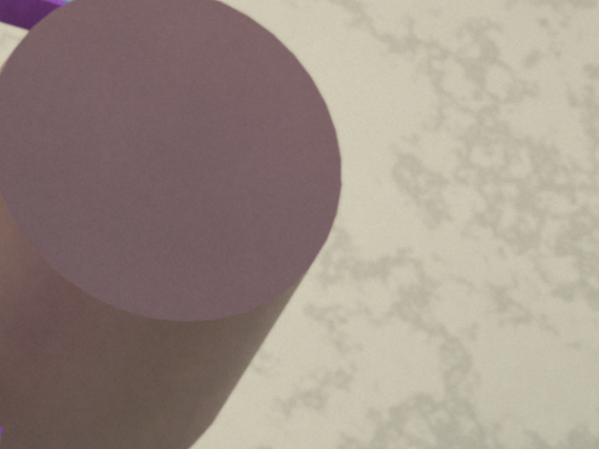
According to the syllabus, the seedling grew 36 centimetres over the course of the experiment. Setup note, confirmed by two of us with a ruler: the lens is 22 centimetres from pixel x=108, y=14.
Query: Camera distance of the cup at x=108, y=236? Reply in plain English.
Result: Measured from the camera, the cup at x=108, y=236 is 21 centimetres away.
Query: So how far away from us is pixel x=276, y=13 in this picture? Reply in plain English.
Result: The depth of pixel x=276, y=13 is 73 centimetres.
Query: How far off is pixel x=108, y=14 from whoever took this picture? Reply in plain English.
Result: The distance from the camera to pixel x=108, y=14 is 22 centimetres.
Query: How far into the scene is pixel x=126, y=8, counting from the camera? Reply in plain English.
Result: Along the camera's viewing axis, pixel x=126, y=8 is 22 centimetres out.
